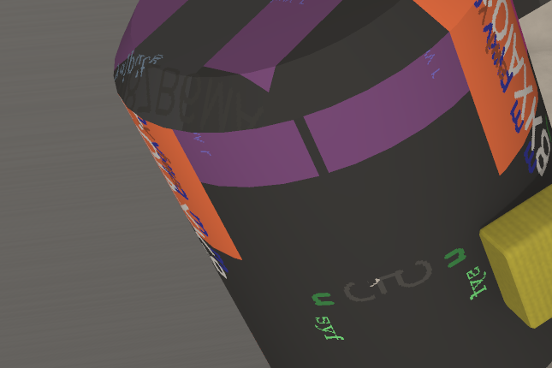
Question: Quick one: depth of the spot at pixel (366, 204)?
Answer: 20 cm

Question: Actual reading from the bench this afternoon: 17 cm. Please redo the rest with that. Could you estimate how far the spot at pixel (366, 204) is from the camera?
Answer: 17 cm

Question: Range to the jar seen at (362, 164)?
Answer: 17 cm

